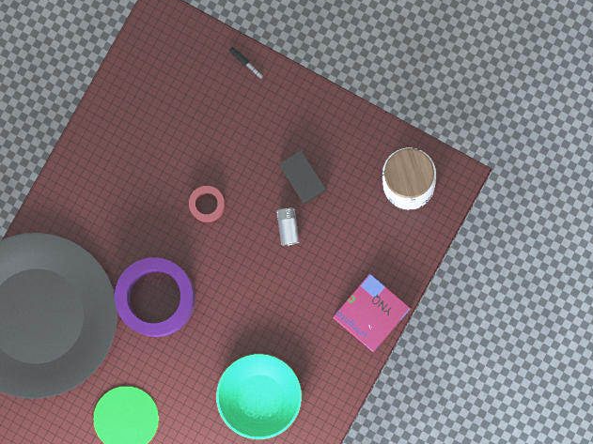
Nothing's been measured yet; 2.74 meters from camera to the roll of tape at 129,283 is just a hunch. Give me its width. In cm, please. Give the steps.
Depth ≈ 369.3 cm
Edge pixels: (118, 279), (191, 315)
Size in the image = √((191 - 118)² + (315 - 279)²) = 81 px
Focal length ≈ 2630 px
Real size = depth × size in the image / focal length = 369.3 × 81 / 2630 = 11.4 cm
